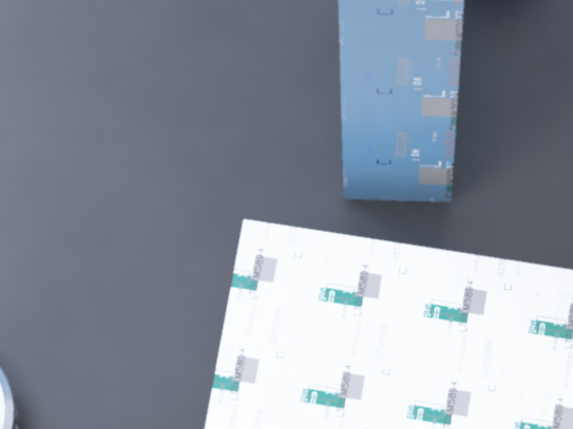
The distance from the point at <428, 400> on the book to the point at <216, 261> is 14 cm.
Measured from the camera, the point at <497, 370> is 168 cm away.
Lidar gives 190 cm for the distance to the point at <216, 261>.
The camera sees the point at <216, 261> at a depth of 190 cm.
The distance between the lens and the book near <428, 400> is 183 cm.
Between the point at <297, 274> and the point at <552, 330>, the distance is 14 cm.
